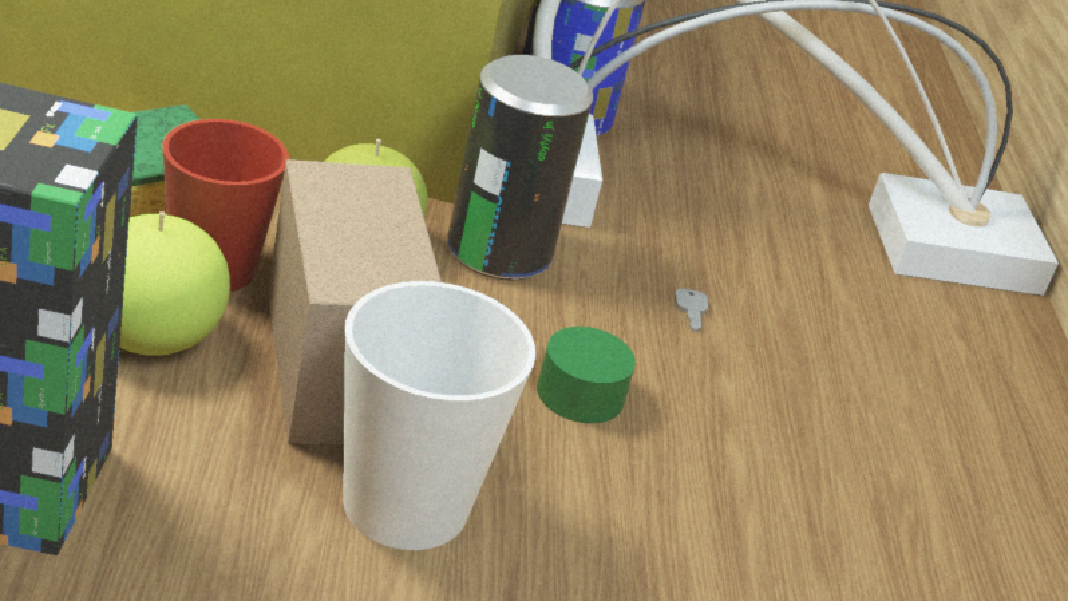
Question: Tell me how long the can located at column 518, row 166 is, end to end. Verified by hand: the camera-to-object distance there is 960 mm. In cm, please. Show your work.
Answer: Distance ~ 96.0 cm (from the question)
Endpoints: (489, 275), (544, 57)
Size in pixels = sqrt((544 - 489)**2 + (275 - 57)**2) = 225 px
Focal length ~ 1630 px
Actual size = distance * size in pixels / focal length = 96.0 * 225 / 1630 = 13.3 cm
